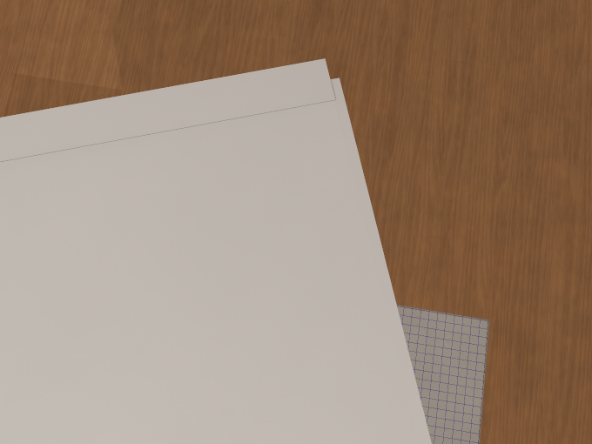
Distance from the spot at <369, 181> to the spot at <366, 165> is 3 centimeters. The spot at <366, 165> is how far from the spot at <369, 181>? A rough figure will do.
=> 3 centimeters
